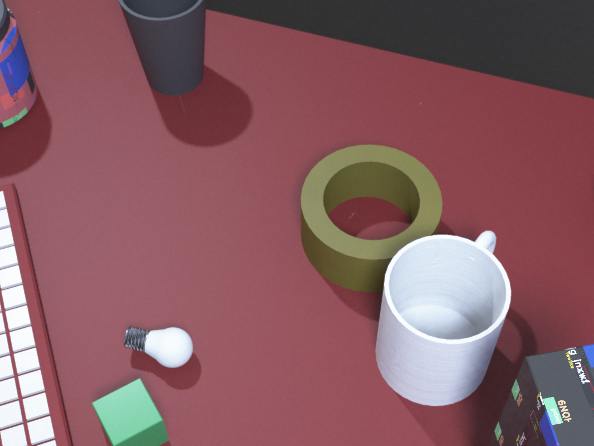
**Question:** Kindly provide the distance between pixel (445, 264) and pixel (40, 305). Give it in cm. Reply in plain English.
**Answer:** A straight line from pixel (445, 264) to pixel (40, 305) would be 31 cm long.

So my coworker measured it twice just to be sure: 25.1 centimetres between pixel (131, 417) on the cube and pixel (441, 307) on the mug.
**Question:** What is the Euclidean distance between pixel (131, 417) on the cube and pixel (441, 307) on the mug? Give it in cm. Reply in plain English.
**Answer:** From pixel (131, 417) on the cube to pixel (441, 307) on the mug it is 25.1 cm.

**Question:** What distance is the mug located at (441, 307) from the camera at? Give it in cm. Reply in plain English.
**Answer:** The distance from the camera to the mug located at (441, 307) is 75.2 cm.

